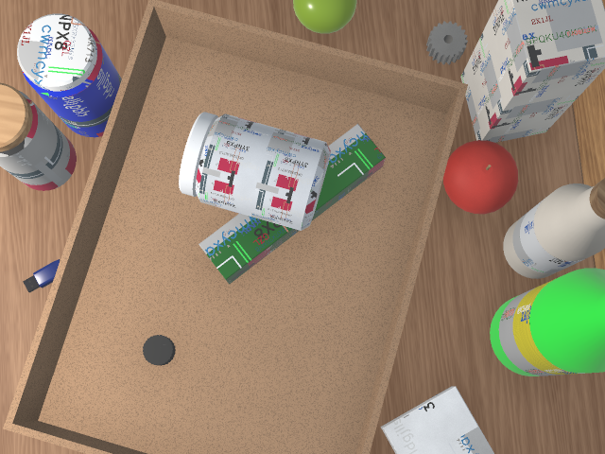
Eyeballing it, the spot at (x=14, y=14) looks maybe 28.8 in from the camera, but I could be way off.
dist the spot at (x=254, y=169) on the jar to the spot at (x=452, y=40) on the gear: 10.4 in
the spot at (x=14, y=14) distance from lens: 35 in
